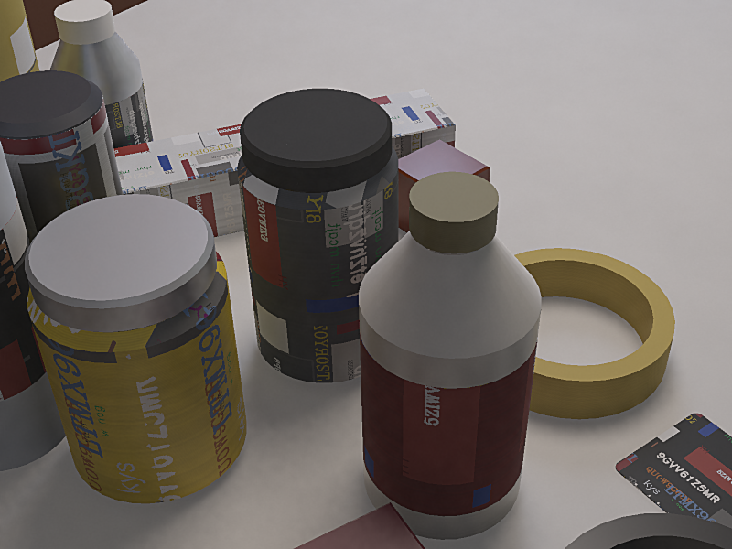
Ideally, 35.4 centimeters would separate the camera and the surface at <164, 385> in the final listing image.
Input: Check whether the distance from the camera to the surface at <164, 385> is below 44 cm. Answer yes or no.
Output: Yes.
